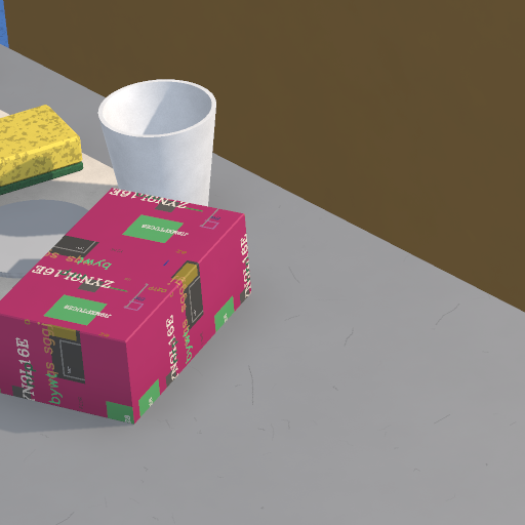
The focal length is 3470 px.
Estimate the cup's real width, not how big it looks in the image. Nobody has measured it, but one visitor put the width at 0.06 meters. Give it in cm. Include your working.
Depth ~ 230.1 cm
Opposite edges: (103, 135), (213, 144)
Apparent span = sqrt((213 - 103)**2 + (144 - 135)**2) = 110 px
True span = depth * apparent span / focal length = 230.1 * 110 / 3470 = 7.3 cm
